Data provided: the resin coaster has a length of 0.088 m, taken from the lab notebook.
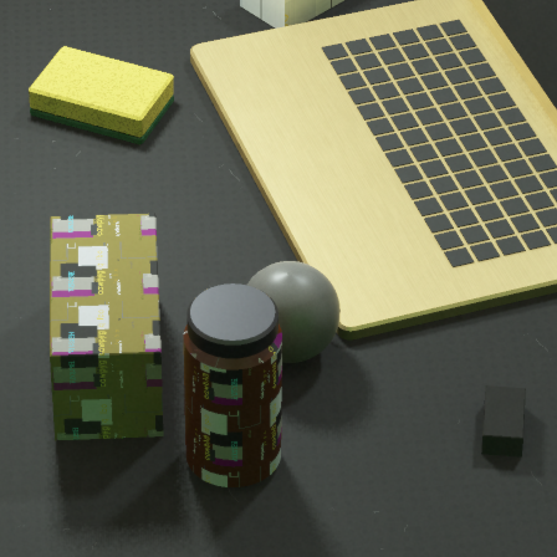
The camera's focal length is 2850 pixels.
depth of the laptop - 2.06 m.
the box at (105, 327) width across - 0.07 m.
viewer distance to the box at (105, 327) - 1.79 m.
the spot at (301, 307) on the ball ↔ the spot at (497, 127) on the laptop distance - 0.29 m.
